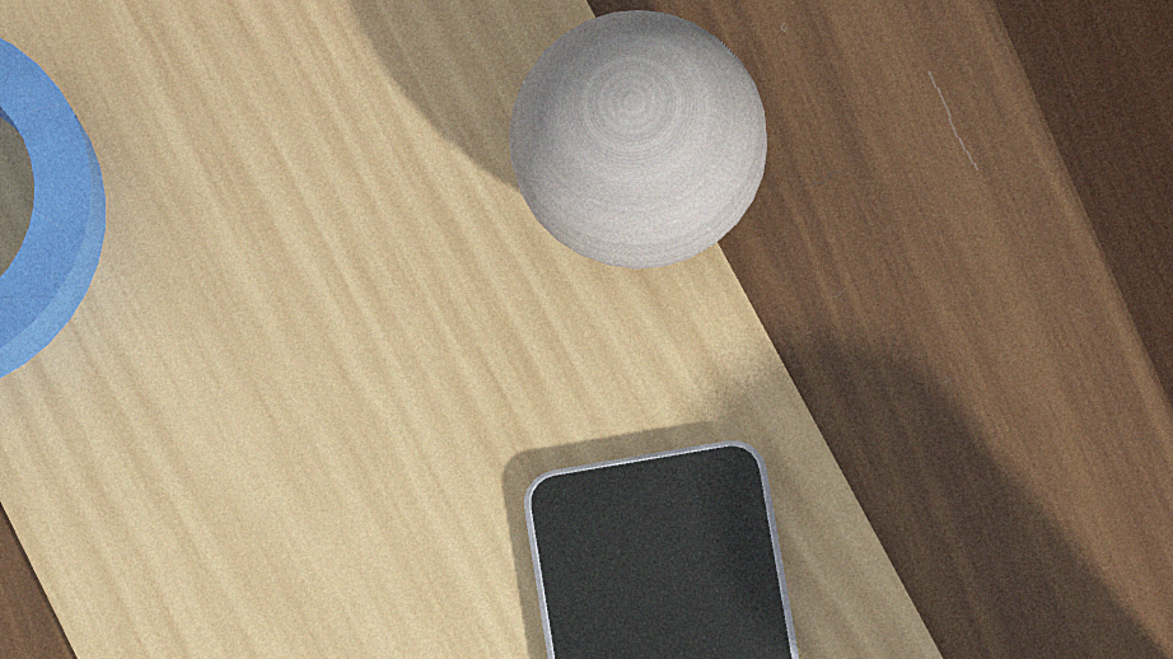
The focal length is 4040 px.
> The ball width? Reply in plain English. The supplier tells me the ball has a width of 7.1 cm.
7.1 cm wide.
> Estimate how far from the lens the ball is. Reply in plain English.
The depth is 110.5 cm.
